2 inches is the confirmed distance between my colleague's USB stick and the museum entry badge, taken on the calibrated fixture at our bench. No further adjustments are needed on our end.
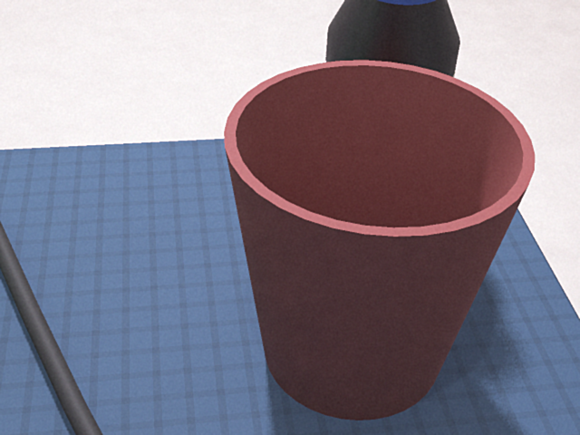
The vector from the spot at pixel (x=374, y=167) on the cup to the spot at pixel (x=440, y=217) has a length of 1 inch.
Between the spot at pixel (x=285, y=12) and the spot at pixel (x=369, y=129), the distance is 84.5 inches.
